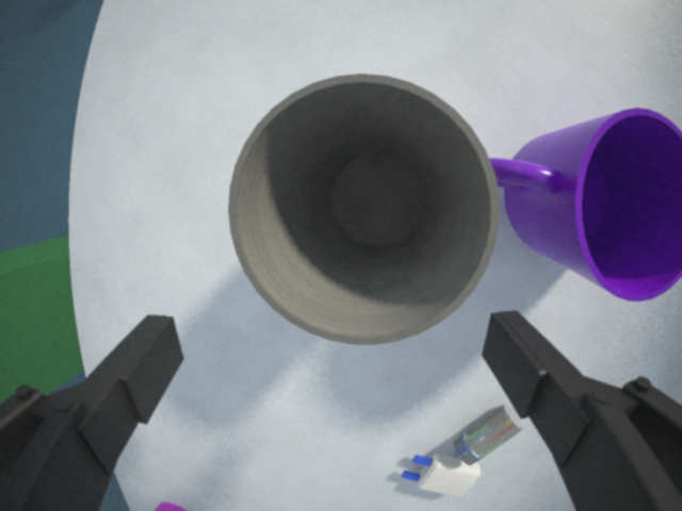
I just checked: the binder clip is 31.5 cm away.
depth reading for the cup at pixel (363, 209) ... 21 cm.
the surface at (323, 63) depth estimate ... 19.8 cm.
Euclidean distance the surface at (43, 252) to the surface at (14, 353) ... 47 cm.
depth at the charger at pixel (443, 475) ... 22.9 cm.
